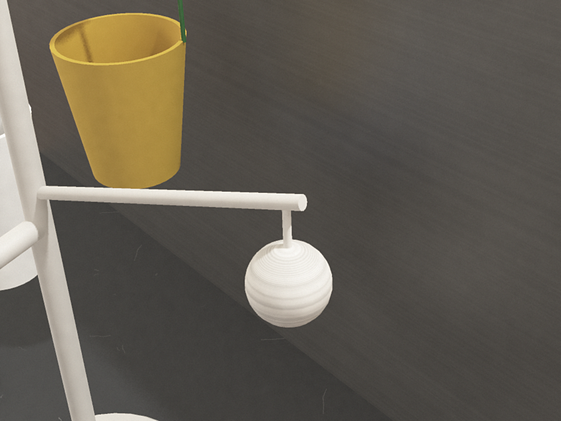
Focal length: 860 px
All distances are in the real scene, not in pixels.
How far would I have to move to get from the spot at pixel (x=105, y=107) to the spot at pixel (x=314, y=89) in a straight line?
13.5cm
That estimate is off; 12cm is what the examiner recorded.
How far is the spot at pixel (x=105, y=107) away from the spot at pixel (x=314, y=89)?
12cm
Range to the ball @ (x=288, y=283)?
33cm
